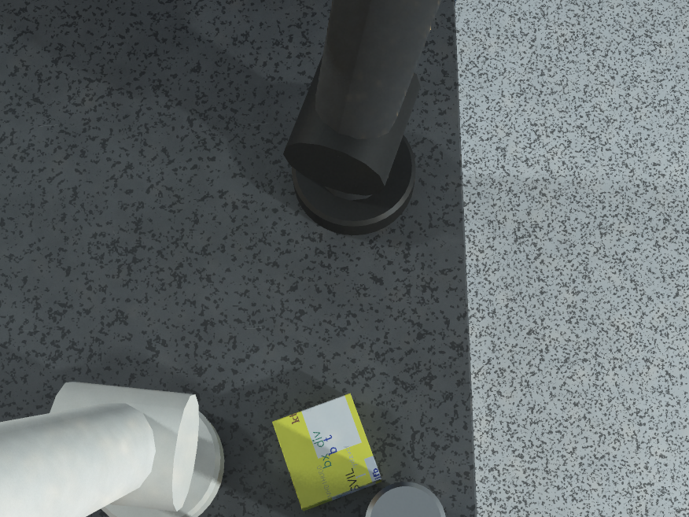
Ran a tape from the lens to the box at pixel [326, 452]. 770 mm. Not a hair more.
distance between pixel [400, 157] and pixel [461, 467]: 257 mm.
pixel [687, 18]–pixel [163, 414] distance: 1185 mm.
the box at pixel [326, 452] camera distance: 770 mm.
